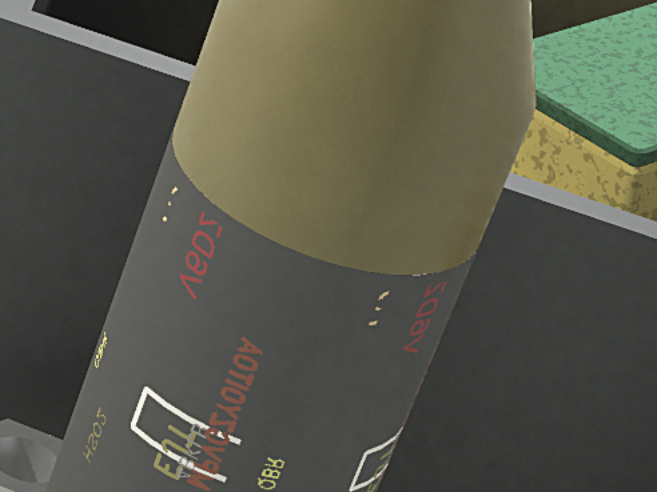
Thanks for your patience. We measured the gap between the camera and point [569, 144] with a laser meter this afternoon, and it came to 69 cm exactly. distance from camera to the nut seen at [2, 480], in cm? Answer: 62.4 cm
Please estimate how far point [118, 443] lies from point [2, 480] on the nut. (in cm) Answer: 7.8 cm
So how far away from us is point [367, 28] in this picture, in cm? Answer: 50.7 cm
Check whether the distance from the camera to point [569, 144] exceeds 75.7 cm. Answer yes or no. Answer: no
